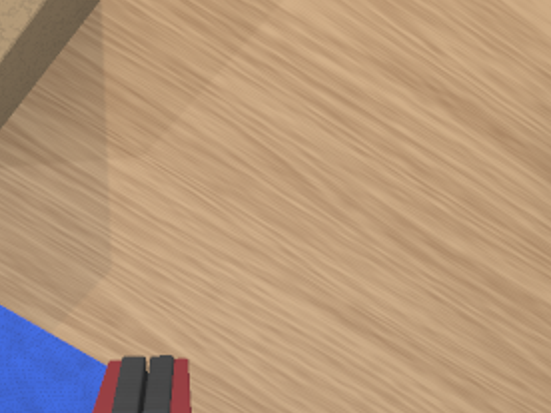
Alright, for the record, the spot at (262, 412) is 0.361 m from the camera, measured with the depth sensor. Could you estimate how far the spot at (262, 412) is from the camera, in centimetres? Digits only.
36.1
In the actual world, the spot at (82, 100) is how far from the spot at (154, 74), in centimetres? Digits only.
4.3
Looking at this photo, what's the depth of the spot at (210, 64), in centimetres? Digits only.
29.2
